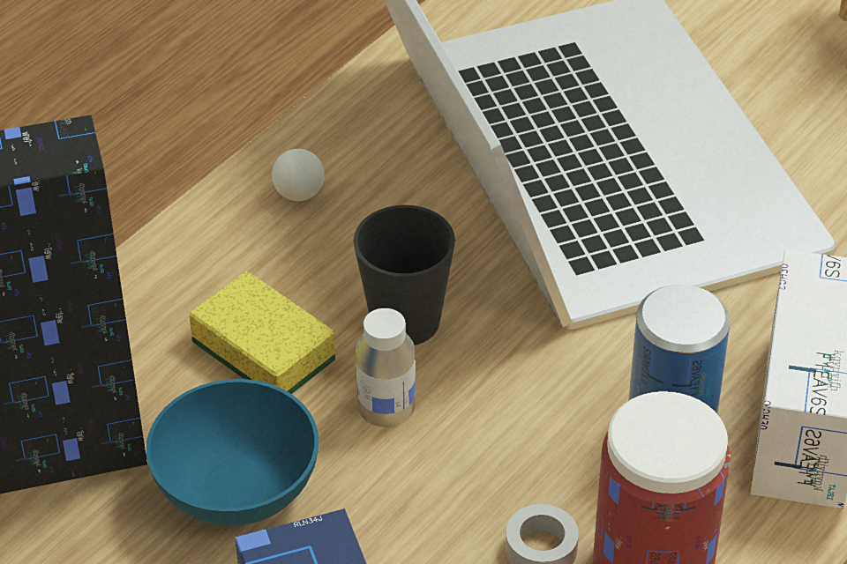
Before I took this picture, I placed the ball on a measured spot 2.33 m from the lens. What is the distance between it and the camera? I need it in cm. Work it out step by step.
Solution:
Distance from the camera ≈ 233.0 cm (from the question)
There's nothing to calculate: the depth is 233.0 cm.
